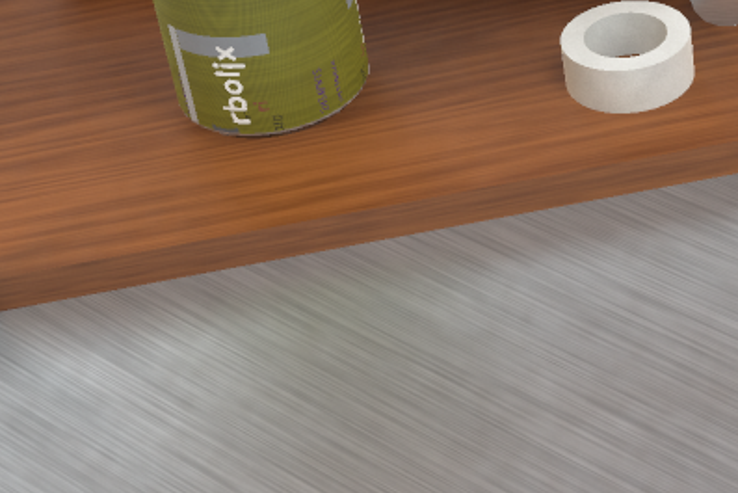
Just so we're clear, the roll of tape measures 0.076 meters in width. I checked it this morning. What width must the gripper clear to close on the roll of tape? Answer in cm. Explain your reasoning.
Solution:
True size = 7.6 cm (as stated)
So the width is 7.6 cm.
